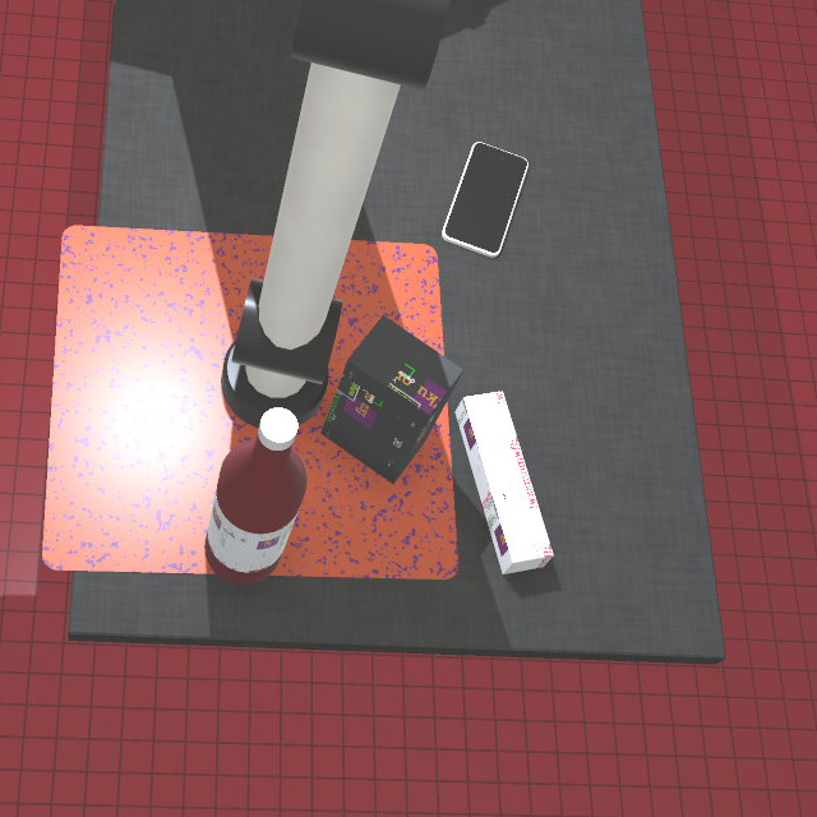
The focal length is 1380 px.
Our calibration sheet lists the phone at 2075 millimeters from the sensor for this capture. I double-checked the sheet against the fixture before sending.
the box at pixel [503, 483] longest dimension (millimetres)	249
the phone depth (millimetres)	2075
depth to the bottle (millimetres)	1547
